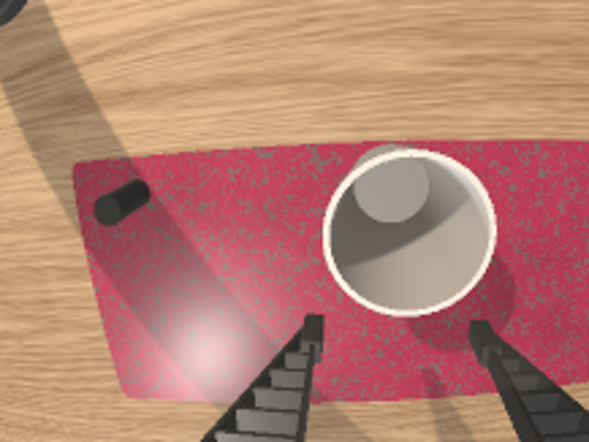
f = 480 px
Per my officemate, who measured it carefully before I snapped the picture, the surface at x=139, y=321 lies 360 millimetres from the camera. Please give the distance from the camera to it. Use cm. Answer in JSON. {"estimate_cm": 36}
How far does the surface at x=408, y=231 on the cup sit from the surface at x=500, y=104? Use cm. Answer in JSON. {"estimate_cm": 10.4}
